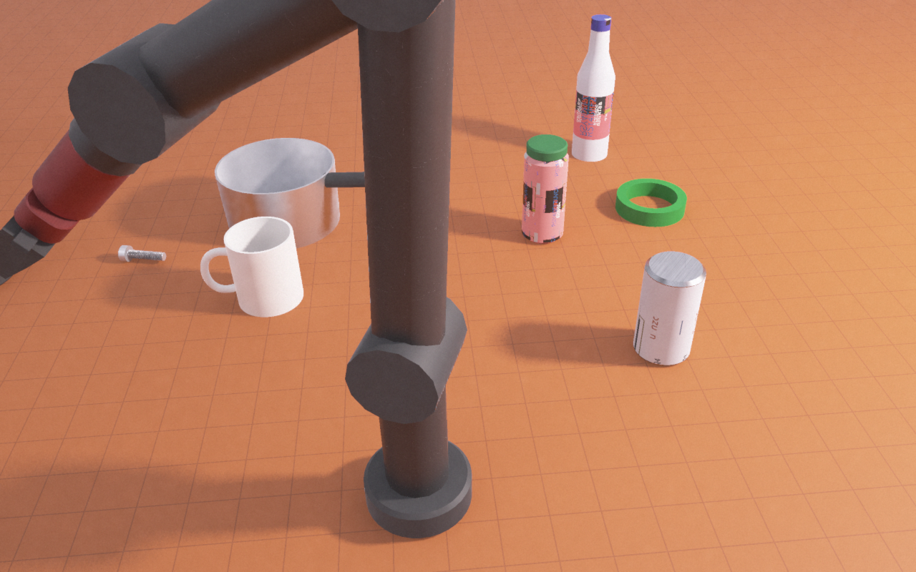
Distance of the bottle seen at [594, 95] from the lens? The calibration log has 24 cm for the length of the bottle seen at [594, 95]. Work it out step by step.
Actual span = 24.0 cm (from the question)
Opposite edges: (587, 161), (602, 14)
Span in pixels = sqrt((602 - 587)^2 + (161 - 14)^2) = 148 px
Focal length: about 790 px
Distance = focal length * actual span / span in pixels = 790 * 24.0 / 148 = 128.1 cm
